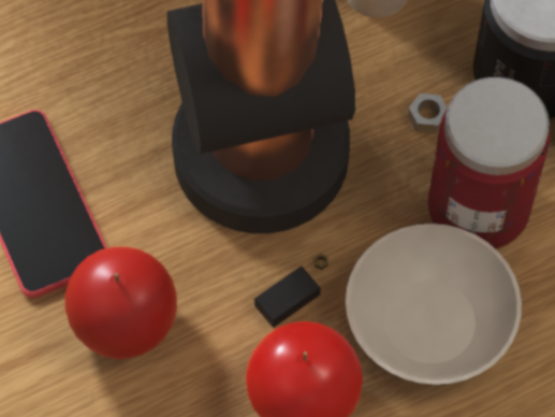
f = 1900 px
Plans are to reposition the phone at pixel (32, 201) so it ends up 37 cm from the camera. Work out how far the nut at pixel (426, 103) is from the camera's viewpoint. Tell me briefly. Looks like 141.2 cm.
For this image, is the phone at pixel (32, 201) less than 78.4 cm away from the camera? No.
